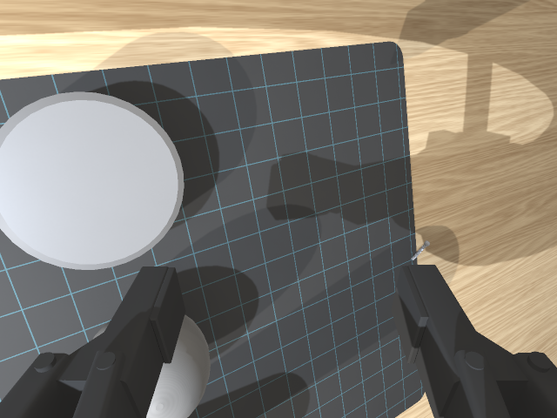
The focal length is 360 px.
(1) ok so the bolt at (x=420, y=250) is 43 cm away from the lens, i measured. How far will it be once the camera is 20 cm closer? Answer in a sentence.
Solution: It works out to 23 cm.
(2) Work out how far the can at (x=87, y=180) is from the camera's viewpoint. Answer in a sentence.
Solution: The camera is separated from the can at (x=87, y=180) by 21.9 cm.
